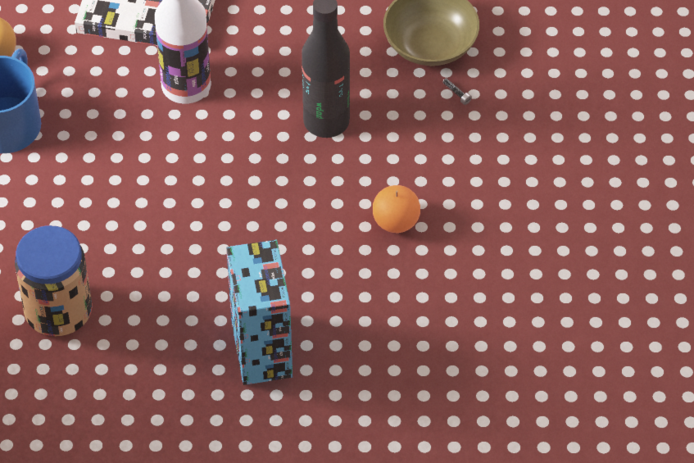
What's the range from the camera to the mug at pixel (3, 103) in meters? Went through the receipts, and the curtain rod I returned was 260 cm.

about 3.3 m

